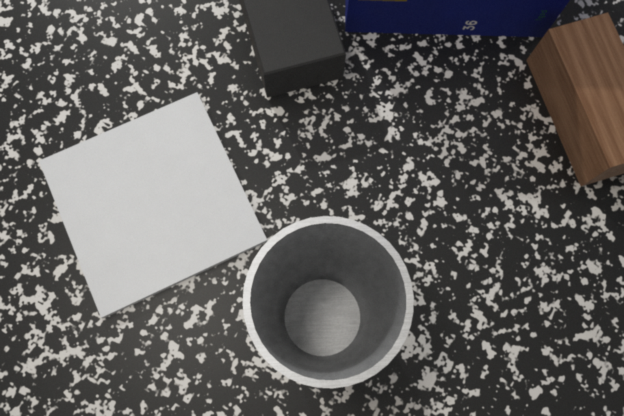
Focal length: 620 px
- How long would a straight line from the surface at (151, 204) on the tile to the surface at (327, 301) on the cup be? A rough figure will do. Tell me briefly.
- roughly 12 centimetres
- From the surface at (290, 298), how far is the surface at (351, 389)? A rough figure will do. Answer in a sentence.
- The distance is about 6 centimetres.
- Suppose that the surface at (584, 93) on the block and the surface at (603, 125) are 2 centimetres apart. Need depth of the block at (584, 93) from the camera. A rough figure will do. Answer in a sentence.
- That's 33 centimetres.
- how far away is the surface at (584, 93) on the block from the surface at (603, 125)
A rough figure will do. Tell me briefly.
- Straight line: 2 centimetres.
